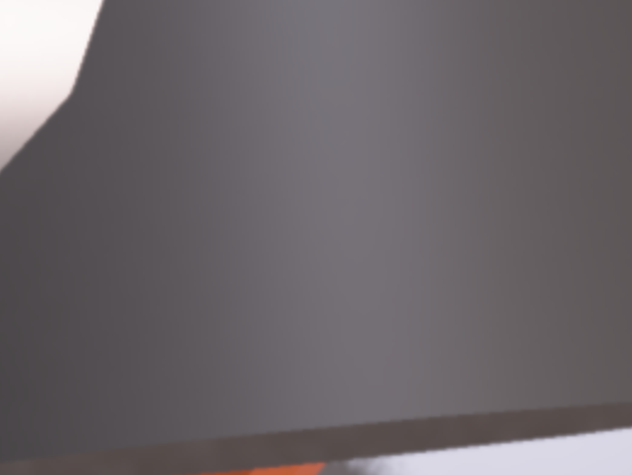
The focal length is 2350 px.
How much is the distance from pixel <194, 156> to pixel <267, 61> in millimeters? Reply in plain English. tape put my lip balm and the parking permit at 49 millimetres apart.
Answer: Somewhere around 9 millimetres.
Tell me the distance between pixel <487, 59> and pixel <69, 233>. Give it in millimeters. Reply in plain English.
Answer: I'd say 34 millimetres.
